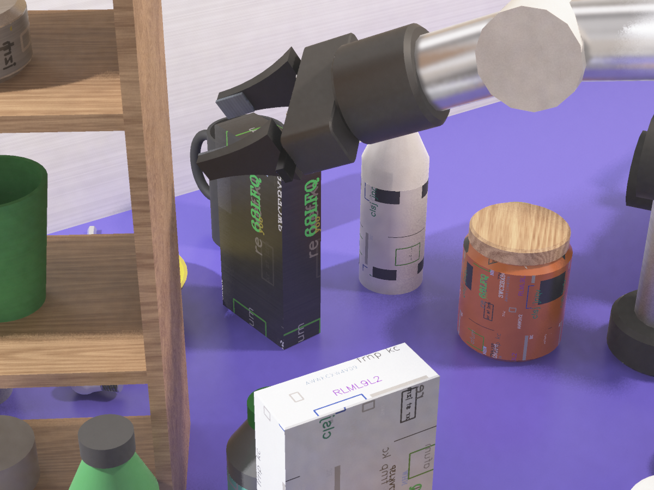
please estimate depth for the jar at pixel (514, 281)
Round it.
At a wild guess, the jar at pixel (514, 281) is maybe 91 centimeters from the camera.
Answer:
88 centimeters
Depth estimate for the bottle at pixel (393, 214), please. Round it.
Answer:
97 centimeters
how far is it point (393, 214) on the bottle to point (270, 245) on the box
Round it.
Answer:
12 centimeters
